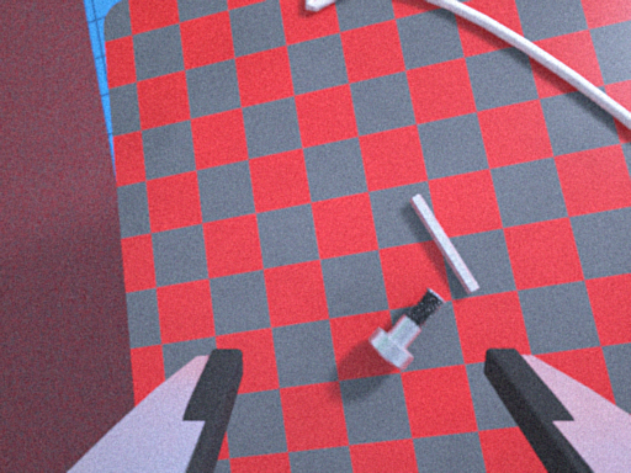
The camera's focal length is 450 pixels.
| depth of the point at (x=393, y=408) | 19 cm |
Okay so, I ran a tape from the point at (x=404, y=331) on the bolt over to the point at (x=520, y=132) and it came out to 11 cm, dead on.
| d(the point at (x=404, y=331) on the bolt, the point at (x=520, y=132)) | 11 cm |
